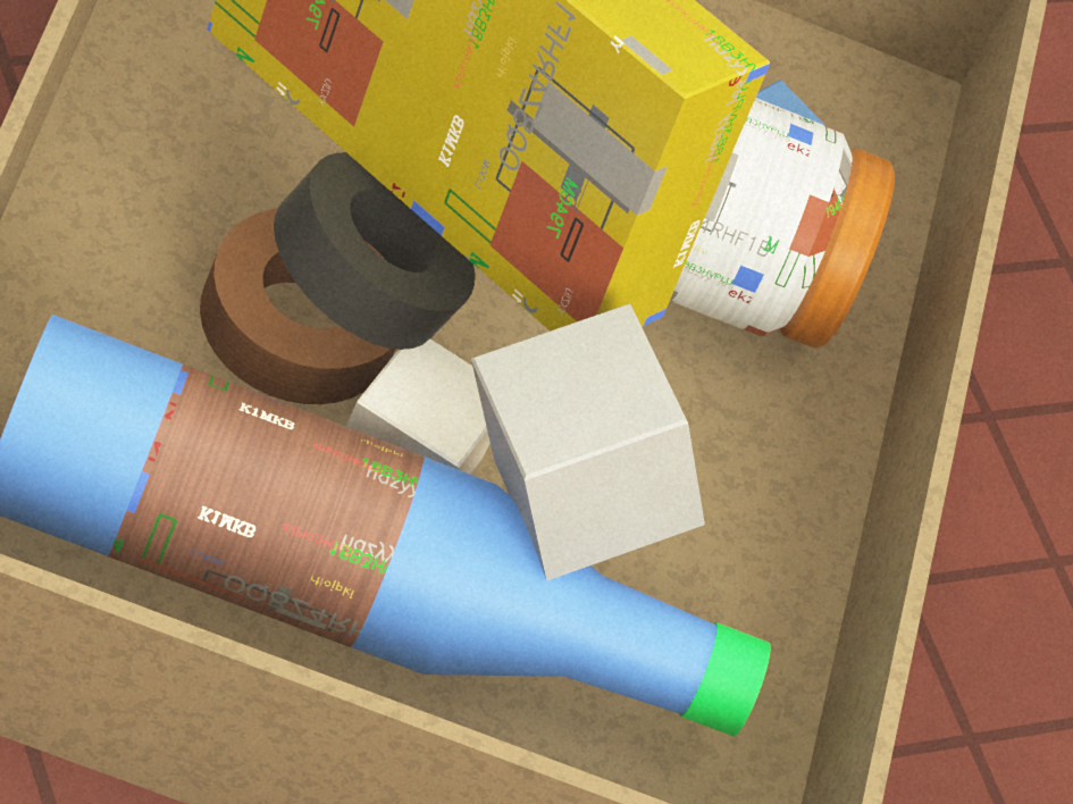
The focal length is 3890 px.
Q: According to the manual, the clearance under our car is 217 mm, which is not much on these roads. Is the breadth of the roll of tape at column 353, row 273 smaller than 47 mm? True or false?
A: False
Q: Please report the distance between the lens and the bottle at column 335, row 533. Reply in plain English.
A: The depth of the bottle at column 335, row 533 is 1111 mm.
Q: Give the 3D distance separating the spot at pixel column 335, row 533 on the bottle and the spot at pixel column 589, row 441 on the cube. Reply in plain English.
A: The vector from the spot at pixel column 335, row 533 on the bottle to the spot at pixel column 589, row 441 on the cube has a length of 79 mm.
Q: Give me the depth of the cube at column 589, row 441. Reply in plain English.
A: The depth of the cube at column 589, row 441 is 1098 mm.
